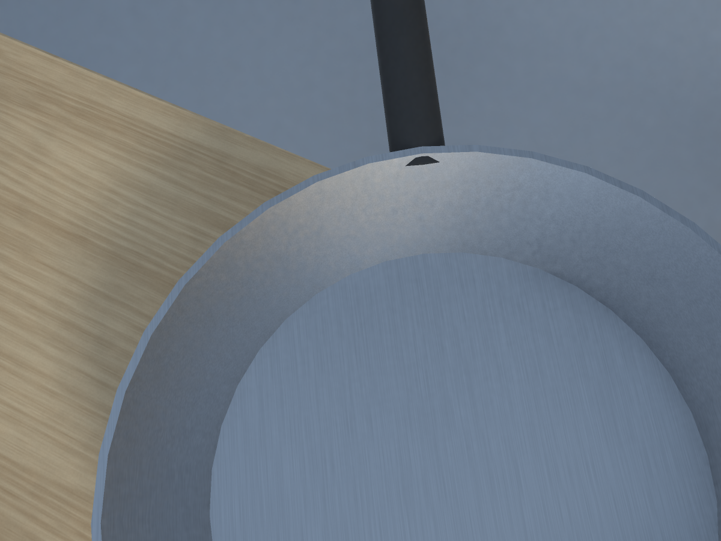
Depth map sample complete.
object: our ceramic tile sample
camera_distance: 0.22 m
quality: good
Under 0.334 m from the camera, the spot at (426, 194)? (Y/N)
Y
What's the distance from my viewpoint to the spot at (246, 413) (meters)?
0.256 m
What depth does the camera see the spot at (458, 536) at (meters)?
0.239 m
